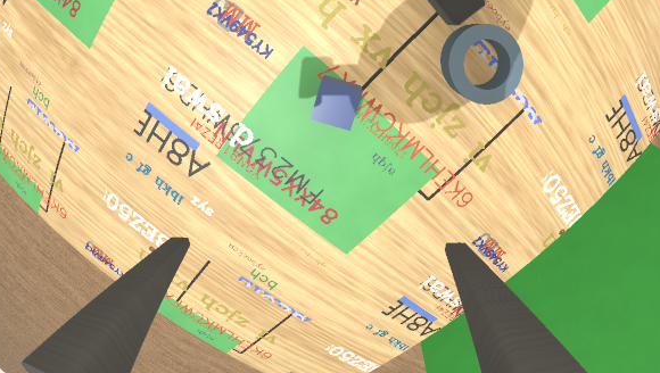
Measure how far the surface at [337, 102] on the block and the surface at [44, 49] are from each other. Roughly 0.256 meters
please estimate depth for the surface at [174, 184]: Roughly 0.246 meters
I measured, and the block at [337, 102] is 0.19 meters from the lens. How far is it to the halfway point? 0.095 meters
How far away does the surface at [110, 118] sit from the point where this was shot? Roughly 0.223 meters
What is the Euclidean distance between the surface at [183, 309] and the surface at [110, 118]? Roughly 0.2 meters
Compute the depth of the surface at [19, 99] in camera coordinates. Roughly 0.214 meters
